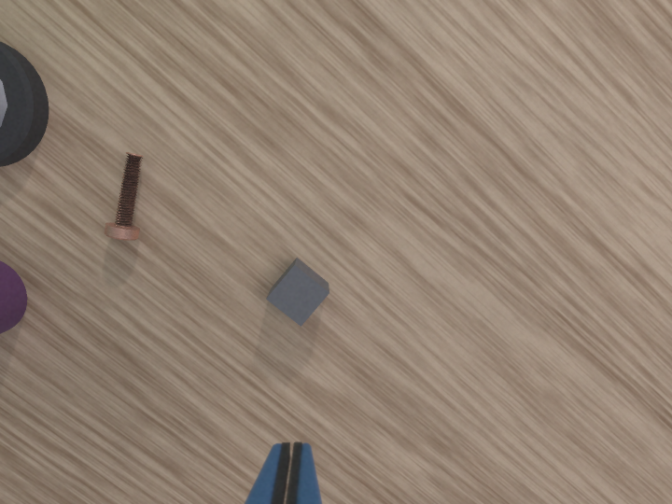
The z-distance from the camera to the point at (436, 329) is 0.35 meters.
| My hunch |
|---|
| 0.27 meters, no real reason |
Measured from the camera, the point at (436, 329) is 0.35 meters away.
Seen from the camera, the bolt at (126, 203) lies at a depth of 0.31 meters.
